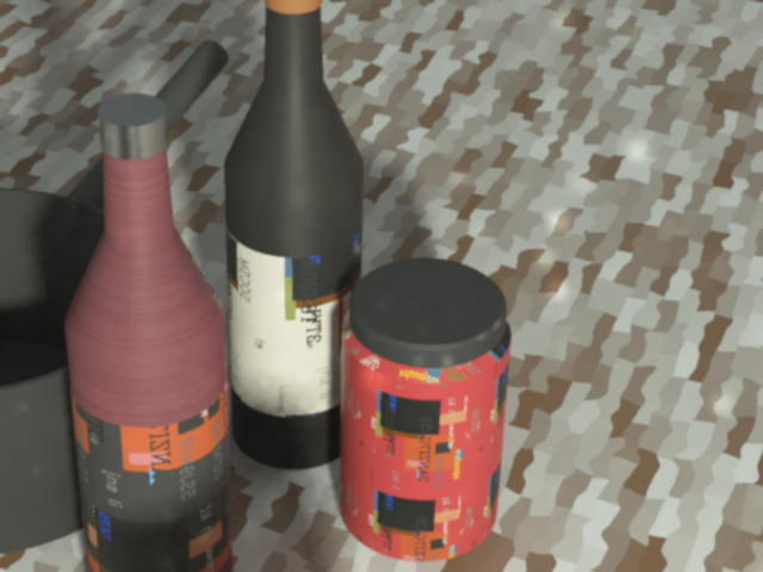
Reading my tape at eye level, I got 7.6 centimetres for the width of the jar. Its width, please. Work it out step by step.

Actual size ≈ 7.6 cm (given)
So the width is 7.6 cm.
